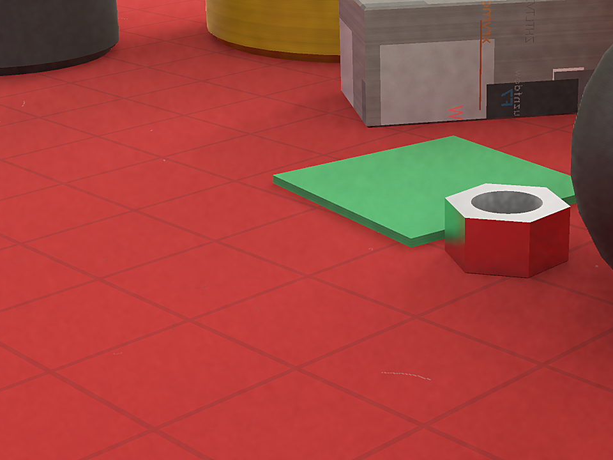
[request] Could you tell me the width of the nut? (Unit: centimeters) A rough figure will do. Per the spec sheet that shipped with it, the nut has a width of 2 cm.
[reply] The span of the nut from edge to edge is 2 cm.
